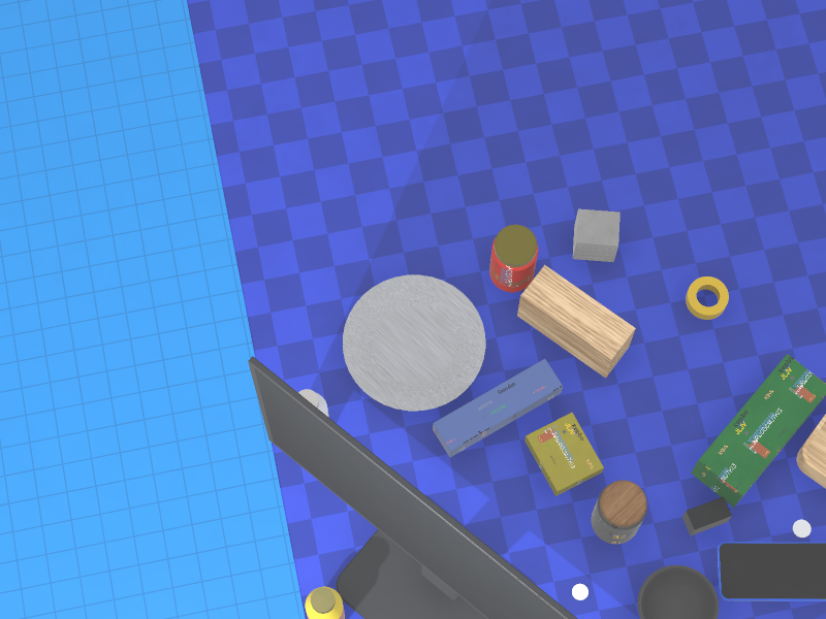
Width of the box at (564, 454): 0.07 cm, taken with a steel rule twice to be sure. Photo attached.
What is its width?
Roughly 0.07 m. The 0.07 cm figure must have the wrong number or unit.
